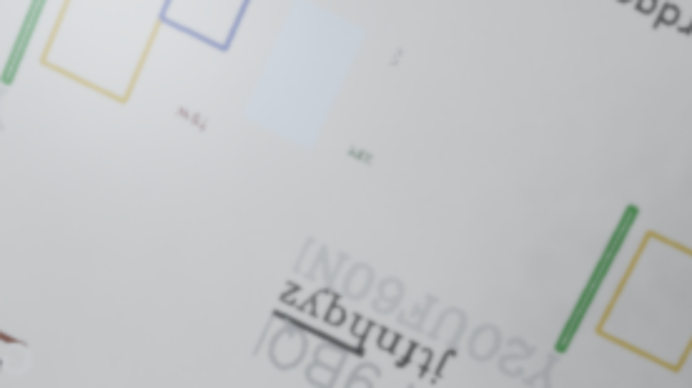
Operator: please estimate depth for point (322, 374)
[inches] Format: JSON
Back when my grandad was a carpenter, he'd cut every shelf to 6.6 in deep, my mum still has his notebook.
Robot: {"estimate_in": 5.4}
